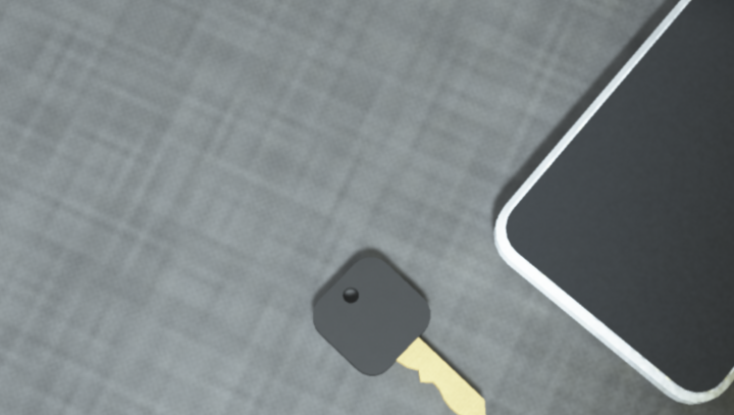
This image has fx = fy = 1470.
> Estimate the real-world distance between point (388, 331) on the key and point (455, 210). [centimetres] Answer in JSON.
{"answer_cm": 3.6}
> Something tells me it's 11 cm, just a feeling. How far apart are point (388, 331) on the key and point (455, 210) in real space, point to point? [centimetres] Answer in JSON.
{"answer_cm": 3.6}
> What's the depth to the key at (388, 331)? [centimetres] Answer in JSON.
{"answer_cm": 35.8}
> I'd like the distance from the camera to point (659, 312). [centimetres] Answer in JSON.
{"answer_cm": 35.6}
